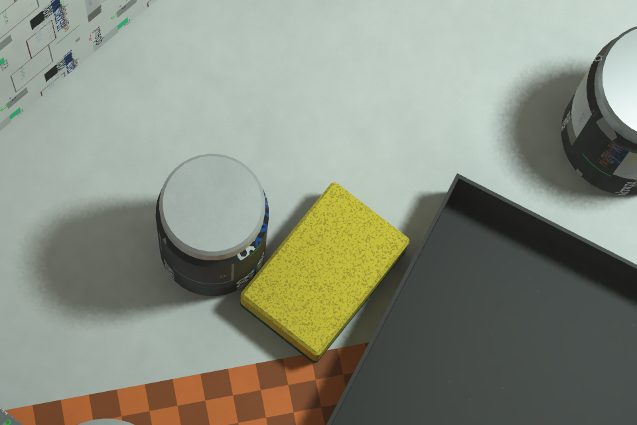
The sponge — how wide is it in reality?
I'd say 2.4 inches.

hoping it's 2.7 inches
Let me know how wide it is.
roughly 2.4 inches

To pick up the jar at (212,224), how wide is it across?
Roughly 2.5 inches.

